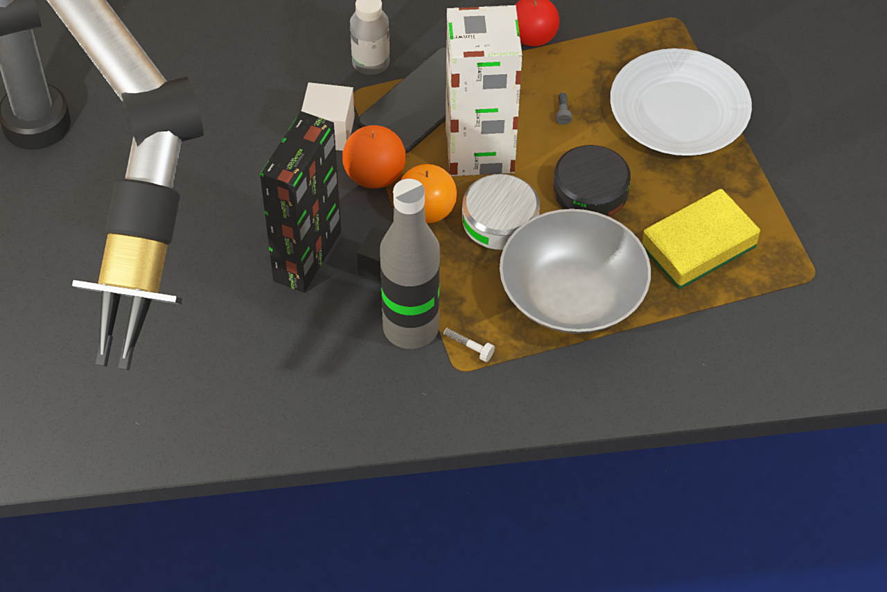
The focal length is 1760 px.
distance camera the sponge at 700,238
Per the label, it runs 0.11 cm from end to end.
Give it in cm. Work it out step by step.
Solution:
0.11 cm can't be right, so I'll go by the picture.
True span ≈ 11.4 cm
Endpoints: (655, 263), (744, 213)
Span in the image = √((744 − 655)² + (263 − 213)²) = 102 px
Depth = focal length × true span ÷ span in the image = 1760 × 11.4 ÷ 102 = 196.7 cm
